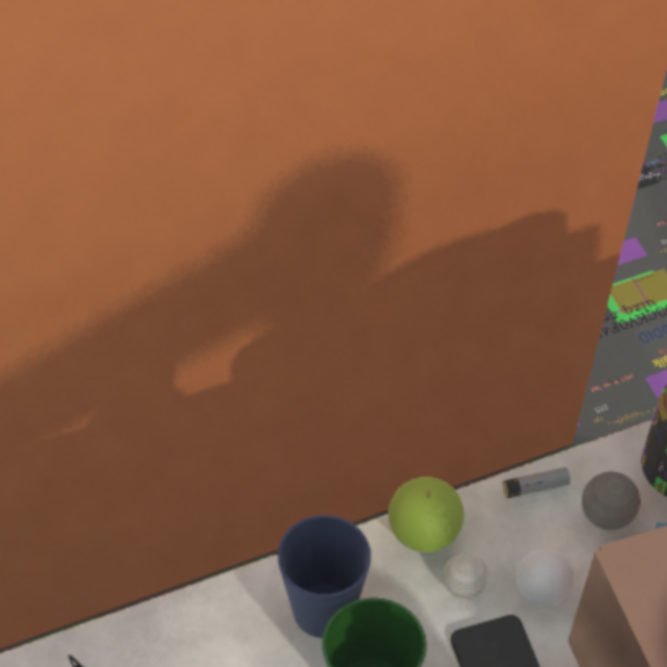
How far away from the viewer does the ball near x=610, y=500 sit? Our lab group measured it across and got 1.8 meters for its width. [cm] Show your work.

1.8 meters can't be right, so I'll go by the picture.
Actual size ≈ 5.4 cm
Opposite edges: (582, 500), (639, 500)
Apparent size = 639 - 582 = 57 px
Focal length ≈ 1610 px
Distance from the camera = focal length · actual size / apparent size = 1610 · 5.4 / 57 = 152.5 cm
